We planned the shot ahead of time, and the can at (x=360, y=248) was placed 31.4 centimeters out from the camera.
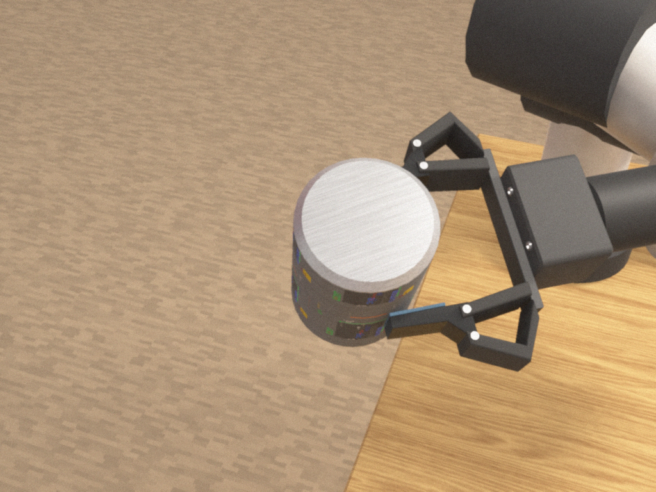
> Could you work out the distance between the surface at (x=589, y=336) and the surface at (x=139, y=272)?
127.3 centimeters.
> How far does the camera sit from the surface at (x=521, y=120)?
216.5 centimeters.
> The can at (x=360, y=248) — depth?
31.4 centimeters.
